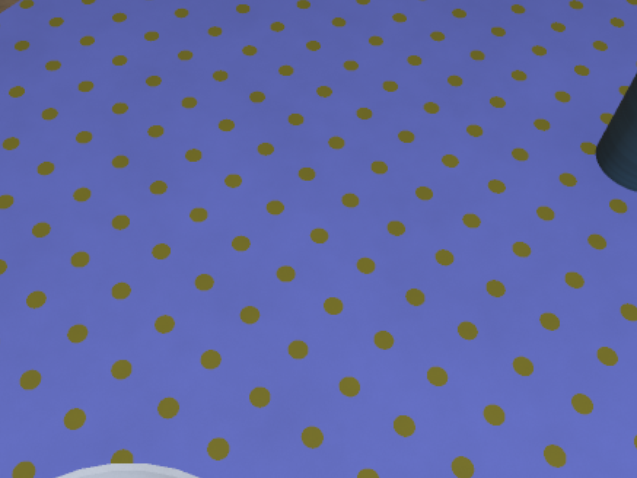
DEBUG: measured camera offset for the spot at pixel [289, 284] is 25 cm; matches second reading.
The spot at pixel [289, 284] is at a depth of 25 cm.
